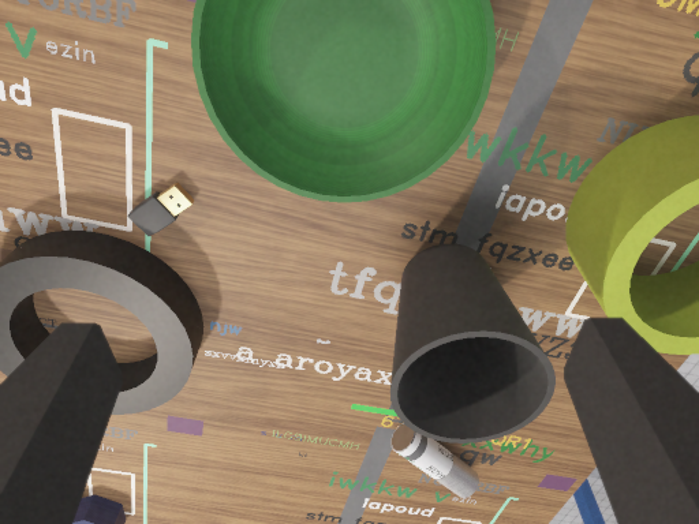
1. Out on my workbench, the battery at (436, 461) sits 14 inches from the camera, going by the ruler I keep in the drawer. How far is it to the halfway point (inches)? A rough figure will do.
7 inches
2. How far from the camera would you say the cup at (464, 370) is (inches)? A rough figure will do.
~11 inches
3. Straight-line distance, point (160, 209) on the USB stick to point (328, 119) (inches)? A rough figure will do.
~4 inches
